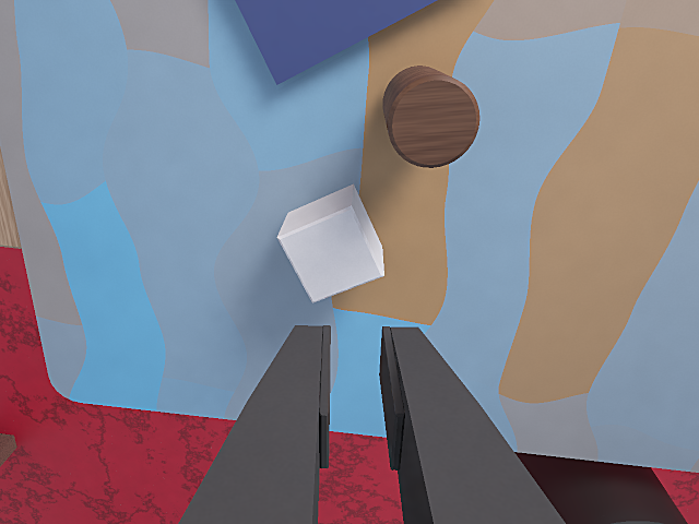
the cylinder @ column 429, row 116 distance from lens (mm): 163
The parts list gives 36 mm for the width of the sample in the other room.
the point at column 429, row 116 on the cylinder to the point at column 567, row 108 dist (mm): 89
